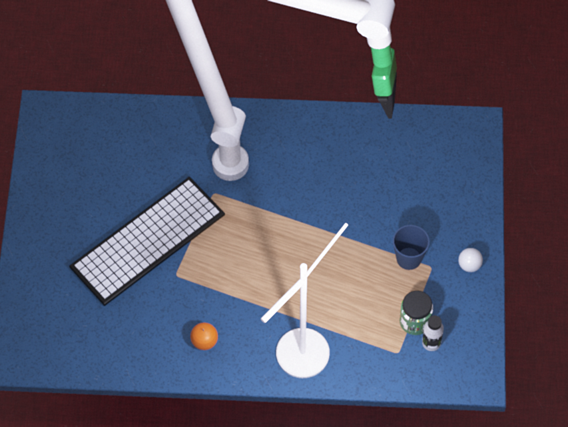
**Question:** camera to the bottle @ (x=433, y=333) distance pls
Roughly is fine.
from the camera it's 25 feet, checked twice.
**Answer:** The scene depth at the bottle @ (x=433, y=333) is 25 feet.

